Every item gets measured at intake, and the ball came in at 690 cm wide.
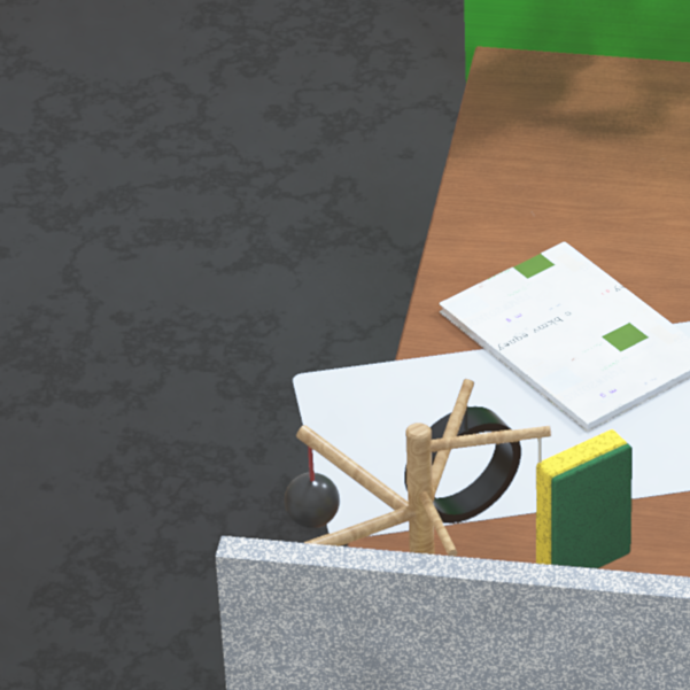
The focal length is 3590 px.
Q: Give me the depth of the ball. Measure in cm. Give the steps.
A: 690 cm can't be right, so I'll go by the picture.
True size ≈ 4.1 cm
Edges: (285, 499), (339, 499)
Size in pixels = 339 − 285 = 54 px
Distance from the camera = focal length × true size ÷ size in pixels = 3590 × 4.1 ÷ 54 = 272.6 cm
